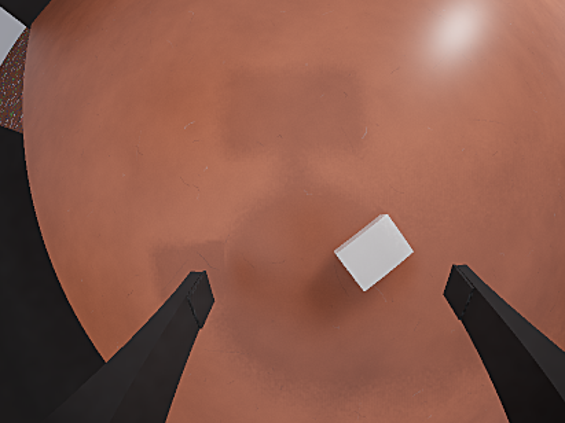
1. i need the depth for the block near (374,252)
11.3 cm.
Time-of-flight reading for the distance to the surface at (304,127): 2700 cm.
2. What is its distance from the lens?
I think there's been a mix-up: it looks like 13.4 cm, not 2700 cm.
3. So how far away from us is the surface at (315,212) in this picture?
13.1 cm.
